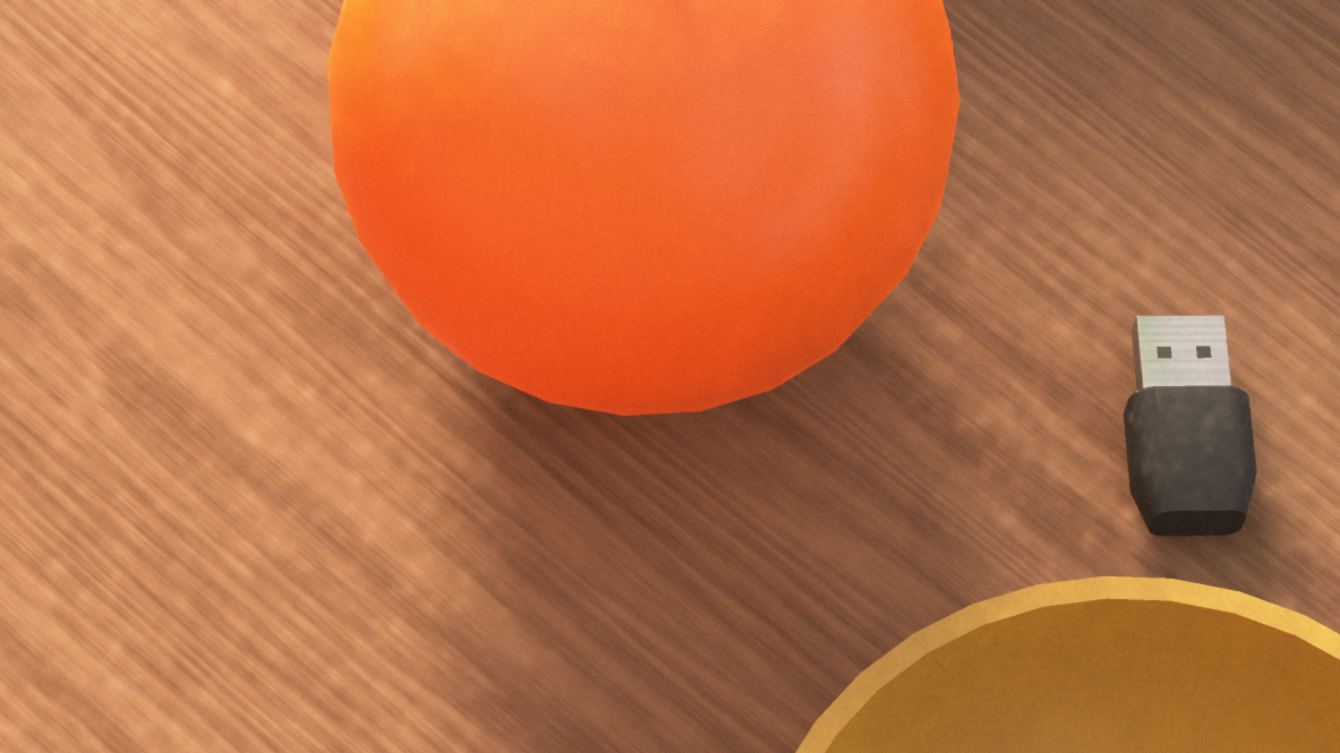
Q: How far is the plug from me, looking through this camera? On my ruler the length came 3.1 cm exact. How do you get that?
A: Real size = 3.1 cm, as given
Edges: (1178, 314), (1198, 534)
Size in pixels = √((1198 - 1178)² + (534 - 314)²) = 221 px
Focal length ≈ 3920 px
Distance = focal length × real size / size in pixels = 3920 × 3.1 / 221 = 55.0 cm
